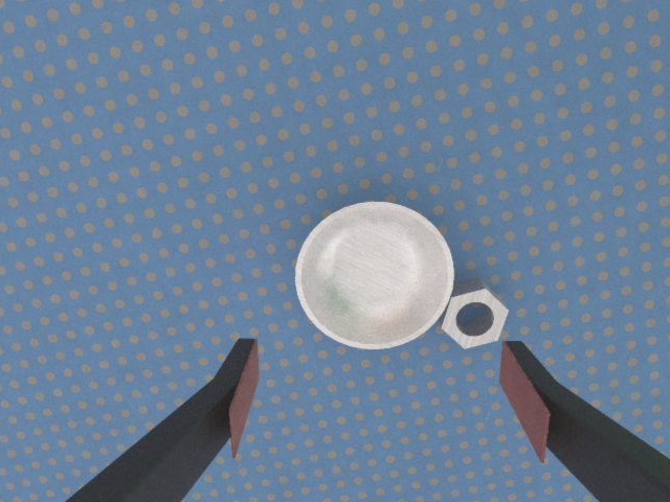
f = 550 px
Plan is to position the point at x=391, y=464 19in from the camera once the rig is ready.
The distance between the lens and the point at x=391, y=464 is 14in.
